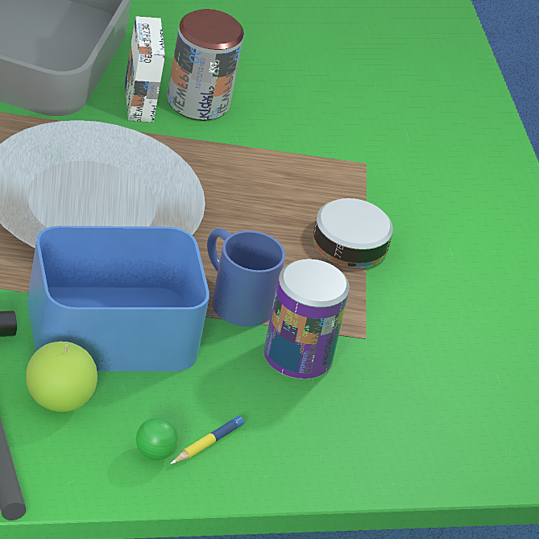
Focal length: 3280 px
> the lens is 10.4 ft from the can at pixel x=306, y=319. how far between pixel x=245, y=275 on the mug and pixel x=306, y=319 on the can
Around 0.3 ft
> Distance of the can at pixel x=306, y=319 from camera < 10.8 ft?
Yes
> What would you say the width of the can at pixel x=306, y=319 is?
Around 0.2 ft
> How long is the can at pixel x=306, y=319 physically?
Around 0.4 ft
